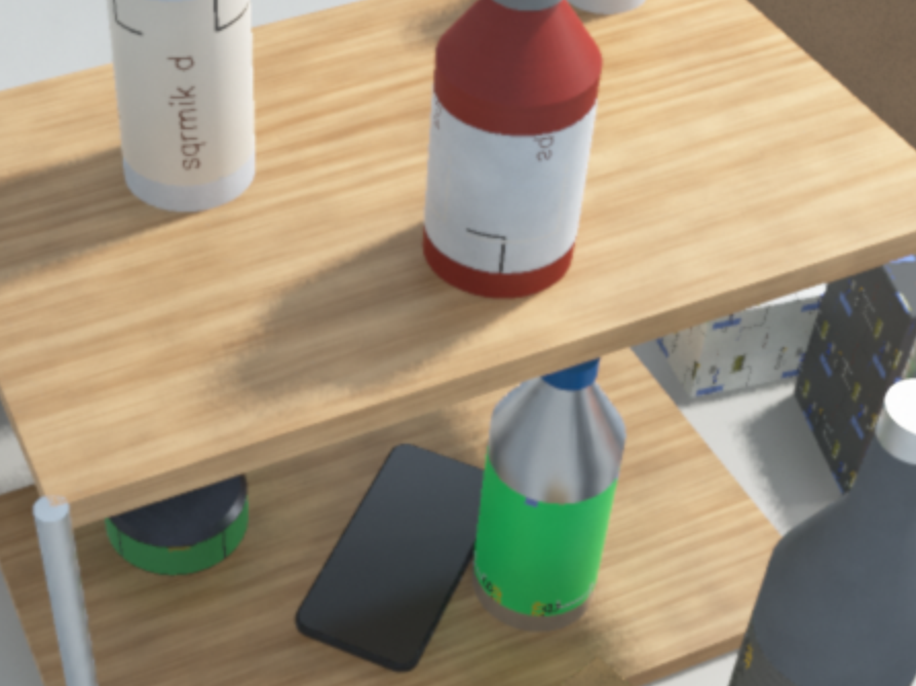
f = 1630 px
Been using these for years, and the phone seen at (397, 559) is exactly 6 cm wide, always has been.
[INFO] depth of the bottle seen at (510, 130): 50.7 cm
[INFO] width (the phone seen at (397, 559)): 6 cm
